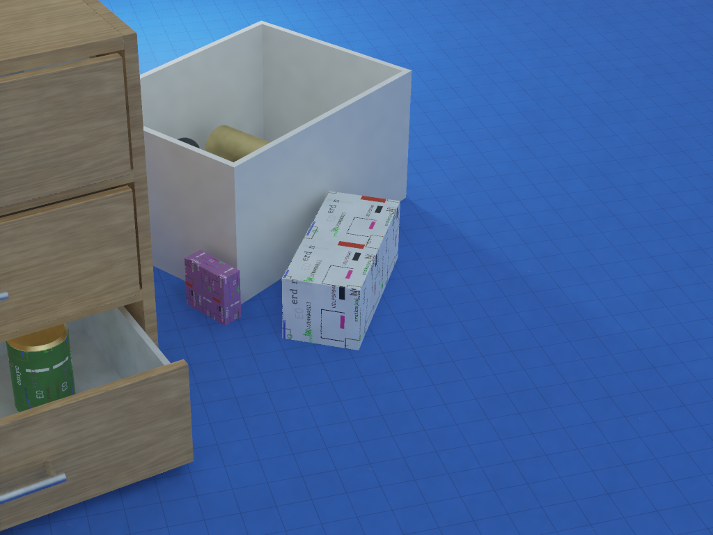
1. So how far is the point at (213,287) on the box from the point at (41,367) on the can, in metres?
0.31 m
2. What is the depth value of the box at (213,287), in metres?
1.88 m
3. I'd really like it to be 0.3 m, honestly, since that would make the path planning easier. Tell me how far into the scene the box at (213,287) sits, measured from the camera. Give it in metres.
1.88 m
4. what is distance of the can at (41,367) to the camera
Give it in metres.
1.64 m
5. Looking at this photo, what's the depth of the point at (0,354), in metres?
1.8 m
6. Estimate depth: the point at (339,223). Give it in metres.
1.94 m
